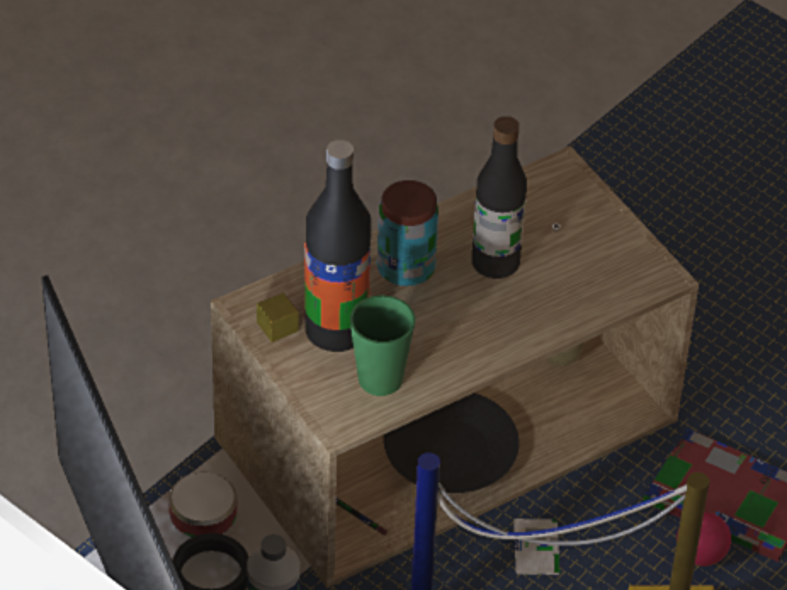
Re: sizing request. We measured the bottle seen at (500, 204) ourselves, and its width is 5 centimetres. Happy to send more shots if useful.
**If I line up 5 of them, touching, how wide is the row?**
25 centimetres.

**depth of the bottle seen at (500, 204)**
~292 centimetres.

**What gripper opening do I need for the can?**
~7 centimetres.

